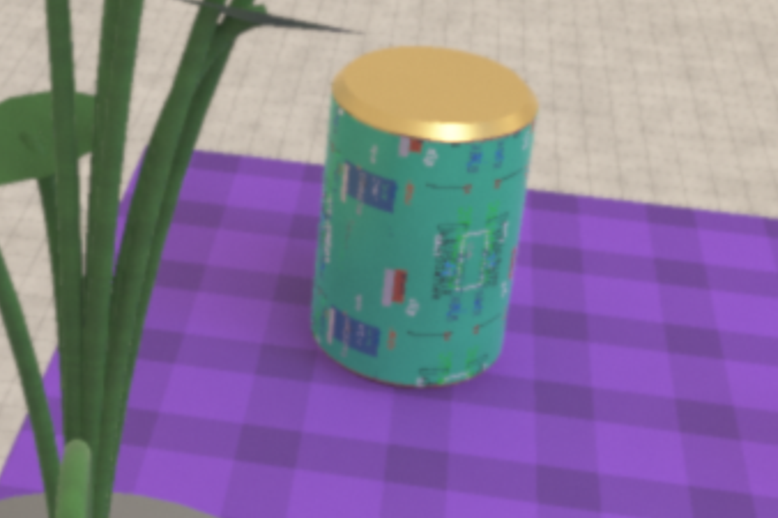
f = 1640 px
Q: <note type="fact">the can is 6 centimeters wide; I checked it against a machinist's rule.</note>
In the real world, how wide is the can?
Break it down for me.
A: Actual size = 6.0 cm (from the question)
There's nothing to calculate: the width is 6.0 cm.
